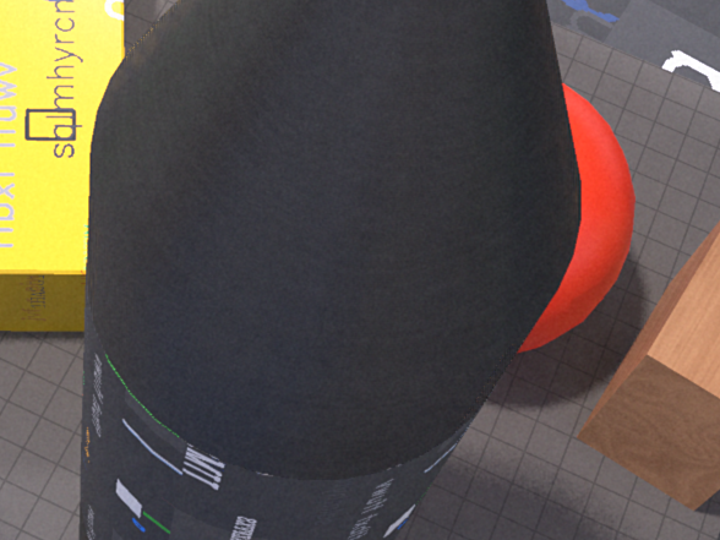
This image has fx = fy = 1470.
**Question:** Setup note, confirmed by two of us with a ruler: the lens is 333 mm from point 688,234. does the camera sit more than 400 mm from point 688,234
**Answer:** no

